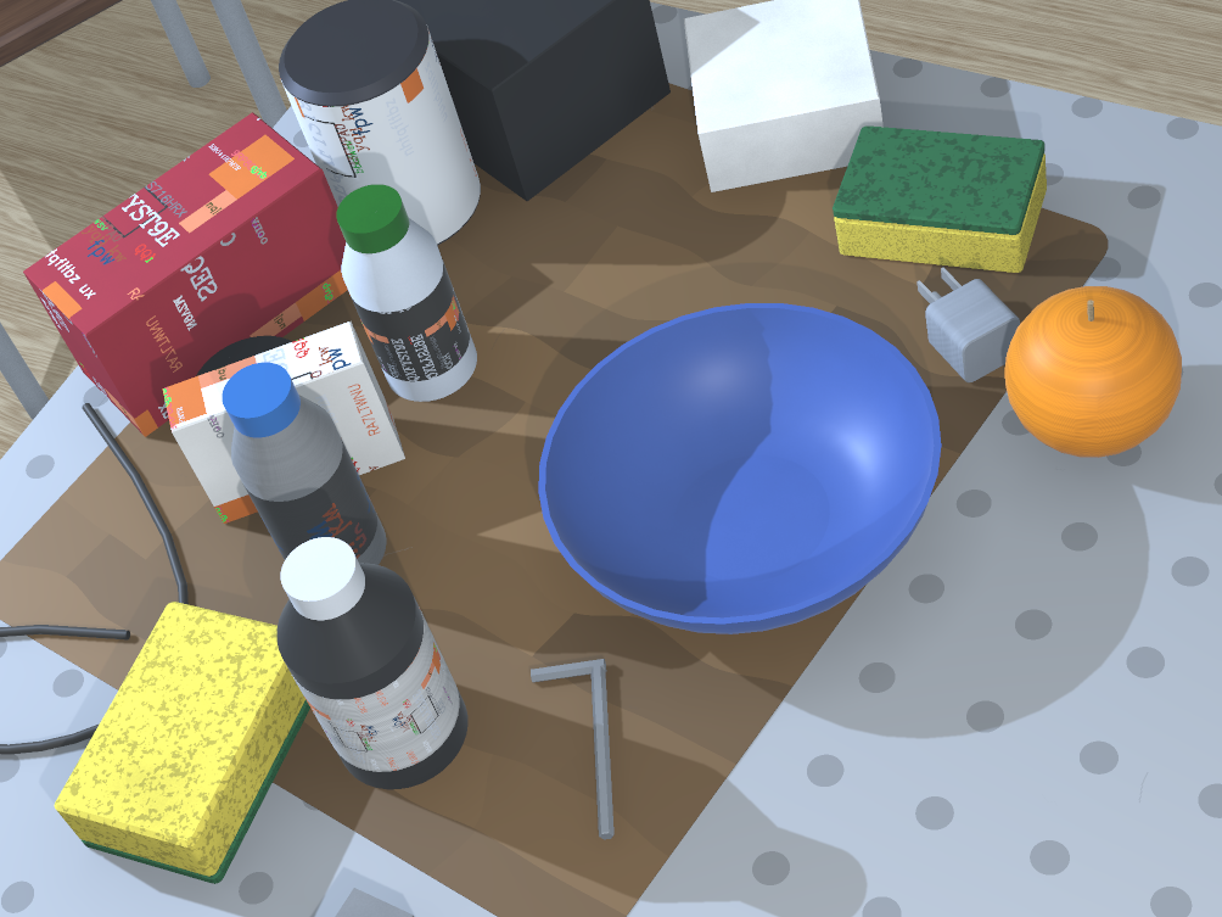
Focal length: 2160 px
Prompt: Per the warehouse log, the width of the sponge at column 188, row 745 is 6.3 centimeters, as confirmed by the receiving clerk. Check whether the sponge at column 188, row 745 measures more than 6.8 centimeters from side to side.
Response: No.

